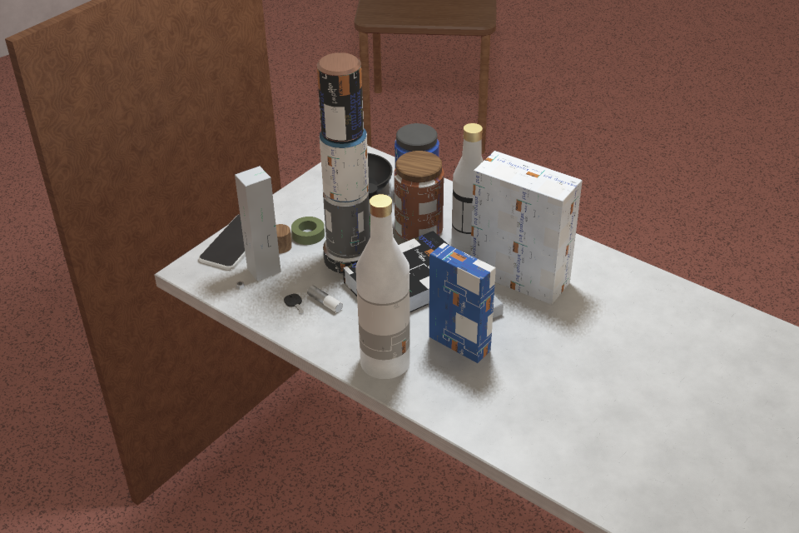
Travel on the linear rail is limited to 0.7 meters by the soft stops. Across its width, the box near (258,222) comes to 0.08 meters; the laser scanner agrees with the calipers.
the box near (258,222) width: 0.08 meters
